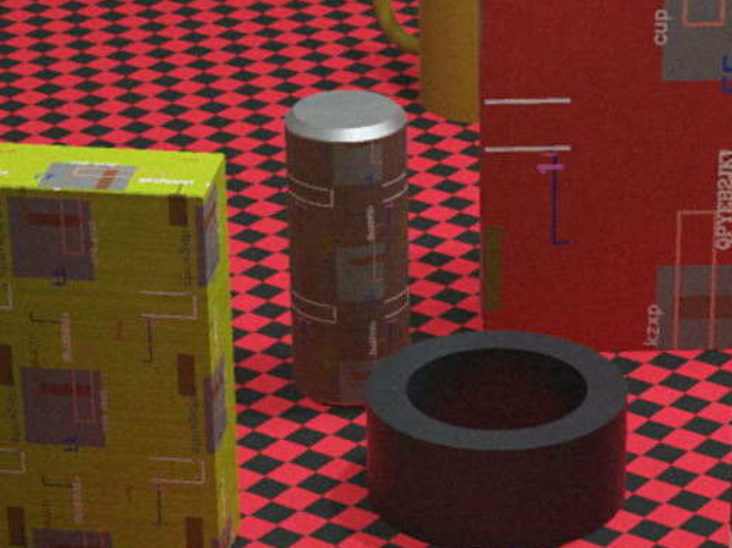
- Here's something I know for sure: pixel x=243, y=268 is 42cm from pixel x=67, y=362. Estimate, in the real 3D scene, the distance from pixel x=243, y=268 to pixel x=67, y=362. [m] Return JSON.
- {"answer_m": 0.42}
